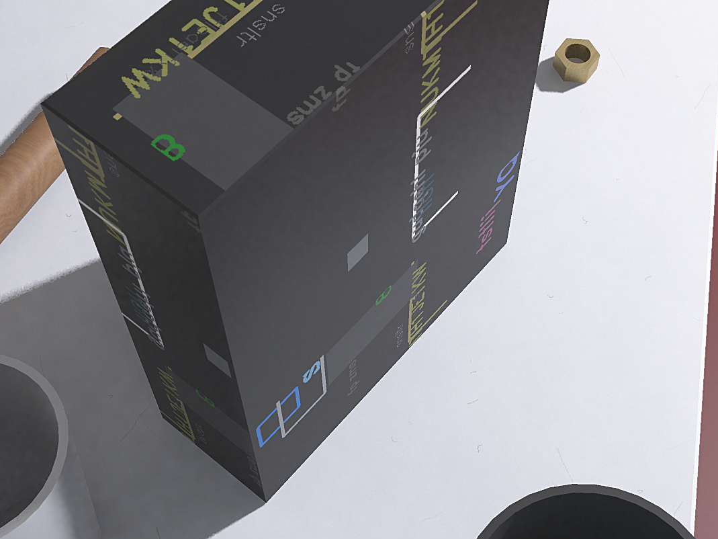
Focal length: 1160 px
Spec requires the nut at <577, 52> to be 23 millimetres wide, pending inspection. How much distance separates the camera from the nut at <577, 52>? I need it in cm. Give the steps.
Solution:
True size ≈ 2.1 cm
Edge pixels: (554, 59), (598, 61)
Size in pixels = √((598 − 554)² + (61 − 59)²) = 44 px
Distance from the camera = focal length × true size / size in pixels = 1160 × 2.1 / 44 = 55.4 cm
